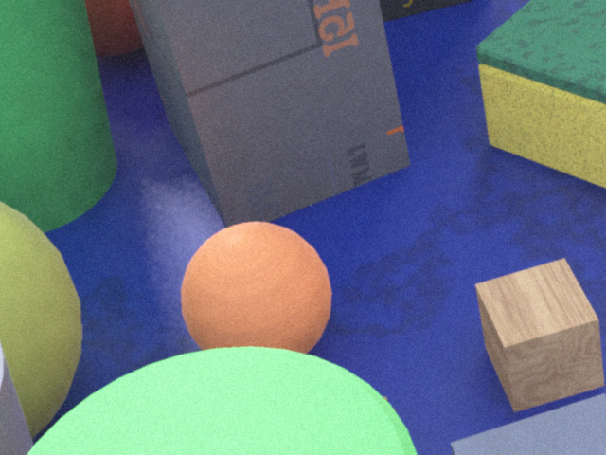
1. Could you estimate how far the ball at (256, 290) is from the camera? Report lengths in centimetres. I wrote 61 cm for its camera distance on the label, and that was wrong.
37.2 cm
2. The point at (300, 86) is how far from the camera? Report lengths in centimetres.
42.5 cm
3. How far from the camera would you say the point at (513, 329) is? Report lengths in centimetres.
35.9 cm
